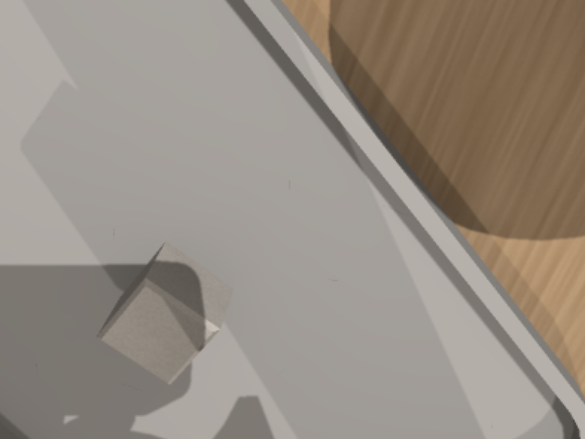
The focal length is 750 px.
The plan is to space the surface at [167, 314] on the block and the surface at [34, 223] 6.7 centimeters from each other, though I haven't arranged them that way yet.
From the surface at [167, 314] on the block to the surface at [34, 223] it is 4.5 centimeters.
